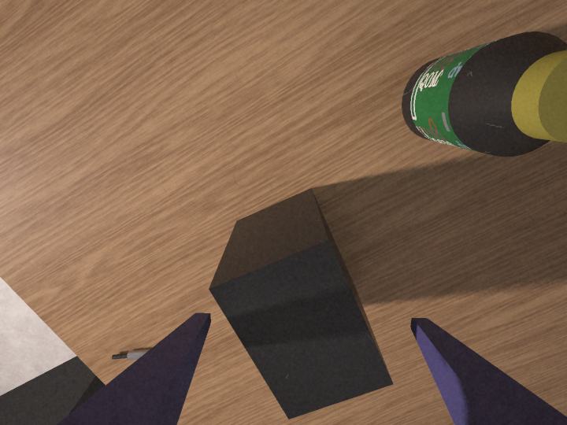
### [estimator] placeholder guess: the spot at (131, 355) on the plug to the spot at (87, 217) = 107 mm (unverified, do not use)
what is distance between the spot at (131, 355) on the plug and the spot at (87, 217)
116 mm or so.

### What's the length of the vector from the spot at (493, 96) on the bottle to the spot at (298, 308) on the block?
About 116 mm apart.

